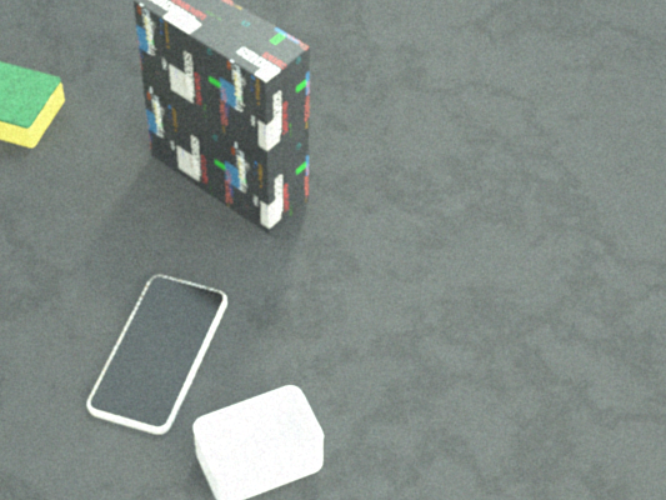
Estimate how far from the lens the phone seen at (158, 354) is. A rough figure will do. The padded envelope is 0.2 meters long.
about 1.2 meters

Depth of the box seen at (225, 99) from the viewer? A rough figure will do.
about 1.2 meters

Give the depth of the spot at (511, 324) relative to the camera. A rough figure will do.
about 1.3 meters

